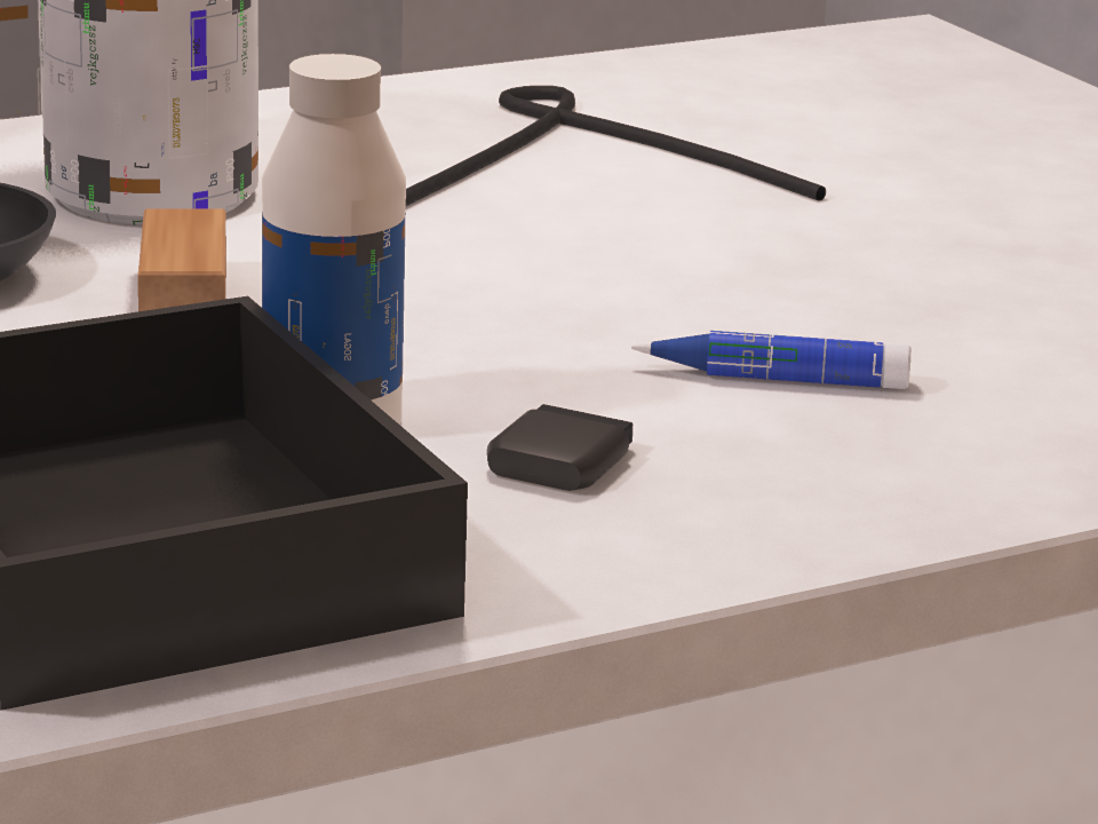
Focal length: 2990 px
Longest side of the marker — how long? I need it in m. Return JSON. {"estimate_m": 0.1}
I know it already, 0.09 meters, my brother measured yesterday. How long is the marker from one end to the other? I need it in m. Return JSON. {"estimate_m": 0.09}
